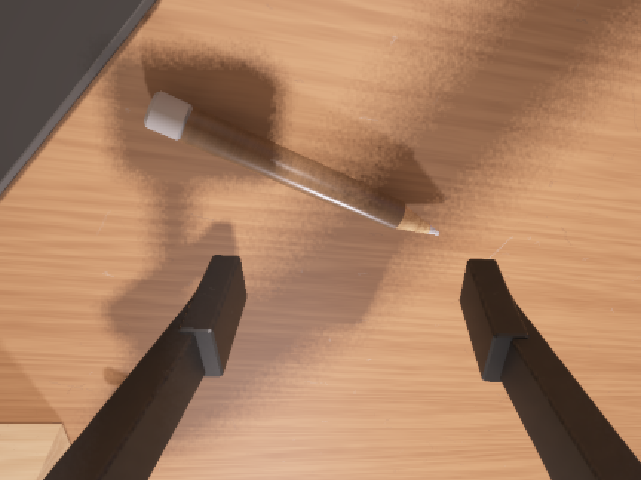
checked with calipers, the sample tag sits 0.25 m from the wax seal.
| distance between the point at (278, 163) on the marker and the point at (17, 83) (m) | 0.08 |
